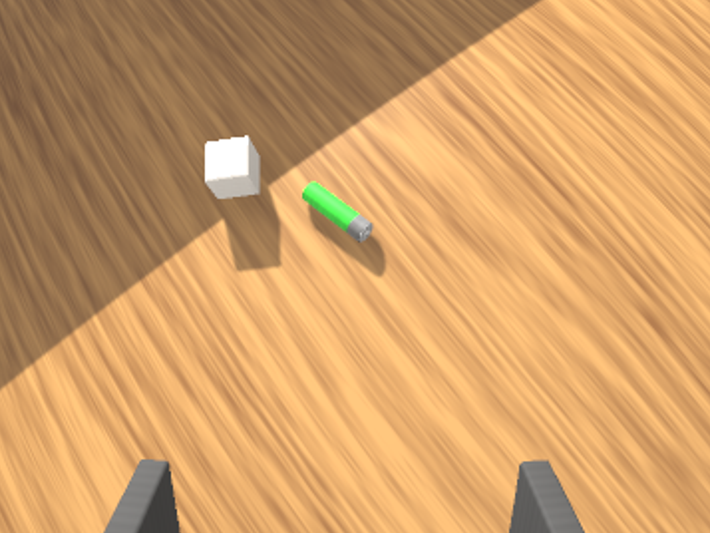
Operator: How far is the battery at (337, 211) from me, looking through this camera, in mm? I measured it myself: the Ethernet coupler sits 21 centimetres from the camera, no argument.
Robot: roughly 400mm
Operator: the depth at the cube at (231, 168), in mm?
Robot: roughly 404mm
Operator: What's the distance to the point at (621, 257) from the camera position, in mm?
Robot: roughly 377mm
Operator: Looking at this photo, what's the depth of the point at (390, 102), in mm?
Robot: roughly 438mm
